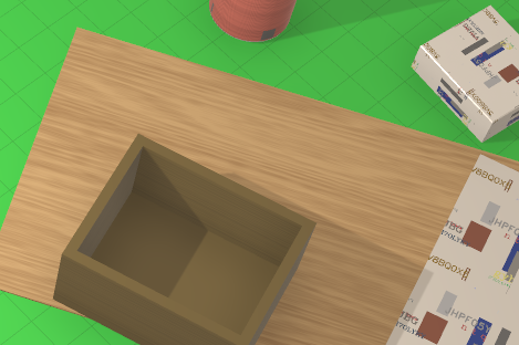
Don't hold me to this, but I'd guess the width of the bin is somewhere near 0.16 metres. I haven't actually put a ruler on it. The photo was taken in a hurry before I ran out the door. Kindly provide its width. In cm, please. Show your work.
Depth: about 135.8 cm
Edge pixels: (89, 211), (274, 308)
Size in the image = sqrt((274 - 89)^2 + (308 - 211)^2) = 209 px
Focal length: about 1940 px
Physical size = depth * size in the image / focal length = 135.8 * 209 / 1940 = 14.6 cm
